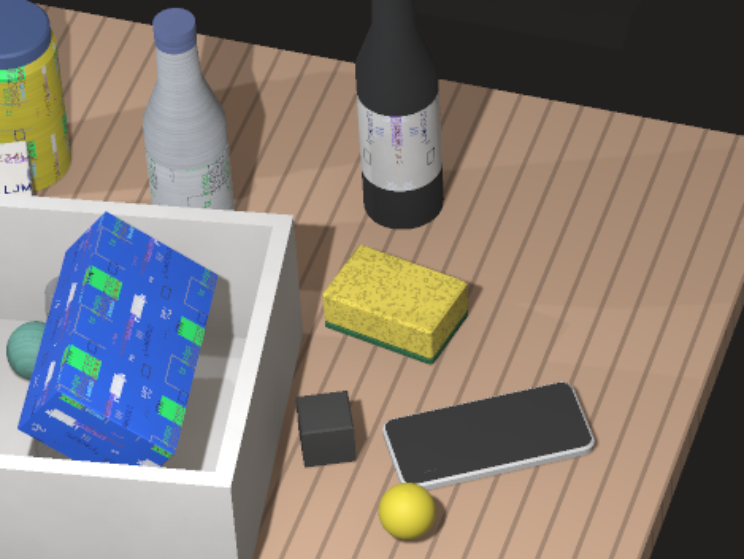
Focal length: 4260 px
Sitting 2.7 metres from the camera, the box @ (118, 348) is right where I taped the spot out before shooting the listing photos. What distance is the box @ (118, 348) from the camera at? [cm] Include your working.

Distance = 270.0 cm (from the question)
So the depth is 270.0 cm.
